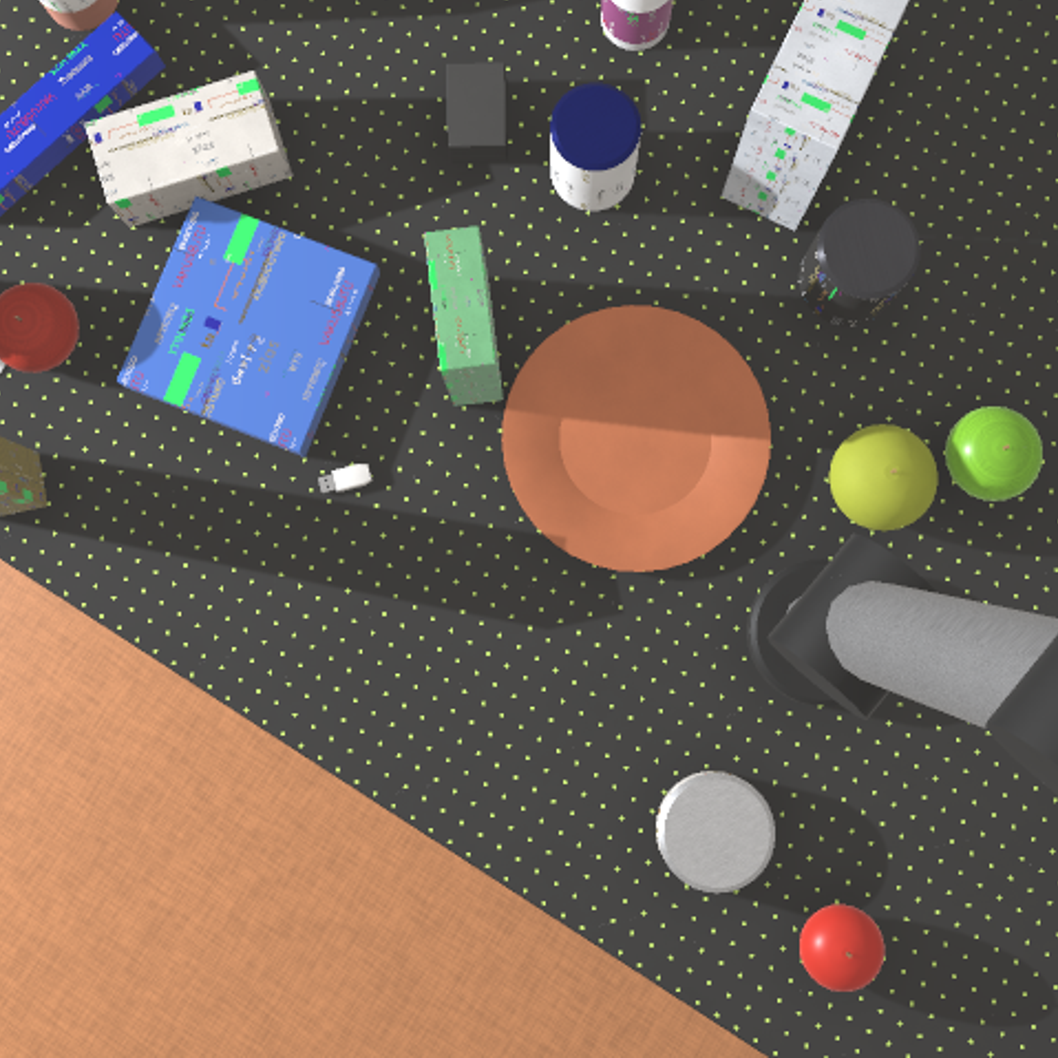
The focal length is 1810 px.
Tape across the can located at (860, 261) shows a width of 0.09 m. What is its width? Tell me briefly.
0.09 m wide.
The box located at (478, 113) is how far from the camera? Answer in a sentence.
The camera is 1.76 m from the box located at (478, 113).
